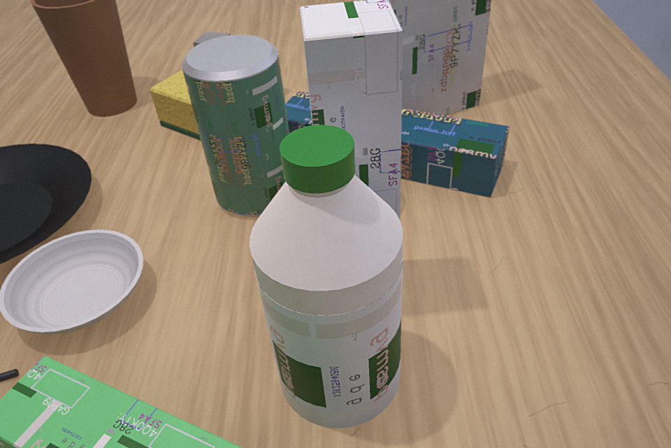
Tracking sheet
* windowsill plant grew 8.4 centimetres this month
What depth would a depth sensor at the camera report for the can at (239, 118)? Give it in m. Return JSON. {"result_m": 0.38}
